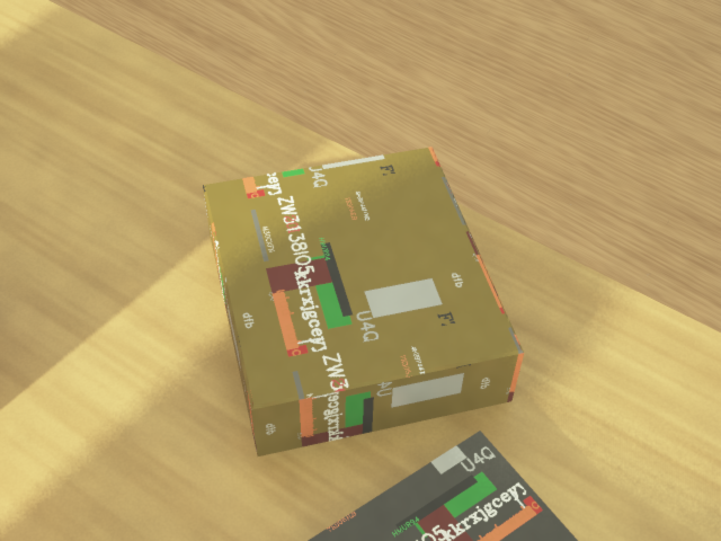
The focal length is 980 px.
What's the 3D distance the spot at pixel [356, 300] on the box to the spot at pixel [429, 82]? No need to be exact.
Roughly 110 cm.

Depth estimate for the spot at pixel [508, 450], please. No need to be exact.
It's 29 cm away.

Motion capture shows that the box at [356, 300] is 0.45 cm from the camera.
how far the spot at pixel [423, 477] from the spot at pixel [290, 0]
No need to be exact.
About 130 cm.

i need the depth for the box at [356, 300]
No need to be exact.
That 0.45 cm doesn't fit this picture. I'd estimate 29 cm.

